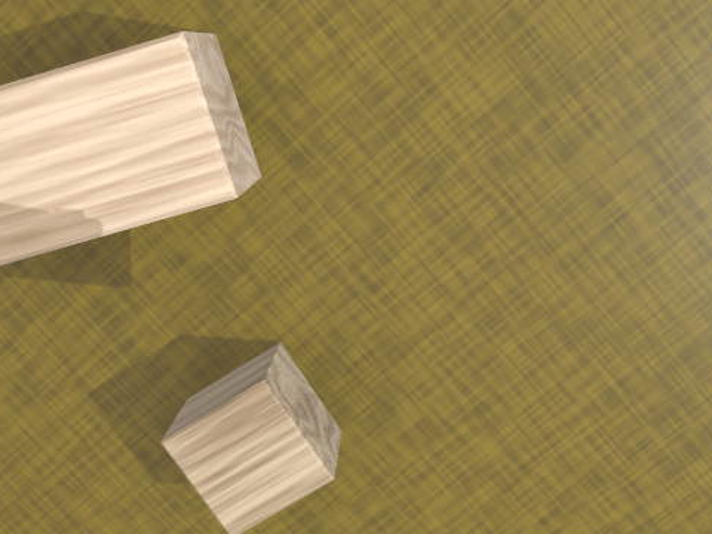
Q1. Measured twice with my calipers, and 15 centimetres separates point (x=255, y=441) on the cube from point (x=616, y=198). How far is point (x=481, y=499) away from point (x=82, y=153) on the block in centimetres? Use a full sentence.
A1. The direct distance between point (x=82, y=153) on the block and point (x=481, y=499) works out to 19.2 centimetres.

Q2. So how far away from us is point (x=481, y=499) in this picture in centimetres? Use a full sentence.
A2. Seen from the camera, point (x=481, y=499) lies at a depth of 35 centimetres.

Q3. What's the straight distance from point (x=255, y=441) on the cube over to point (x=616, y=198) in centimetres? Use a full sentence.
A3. In the real scene, point (x=255, y=441) on the cube and point (x=616, y=198) are separated by 15 centimetres, point to point.

